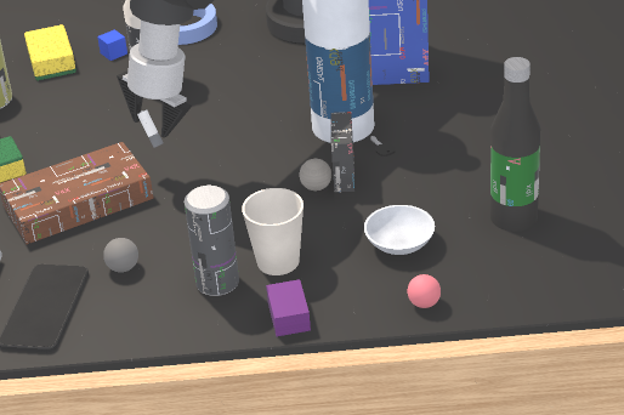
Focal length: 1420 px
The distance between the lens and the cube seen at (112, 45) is 2.17 m.
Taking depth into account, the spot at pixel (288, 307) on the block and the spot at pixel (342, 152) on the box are 0.27 m apart.
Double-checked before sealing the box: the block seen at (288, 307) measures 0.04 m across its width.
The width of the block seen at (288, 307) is 0.04 m.
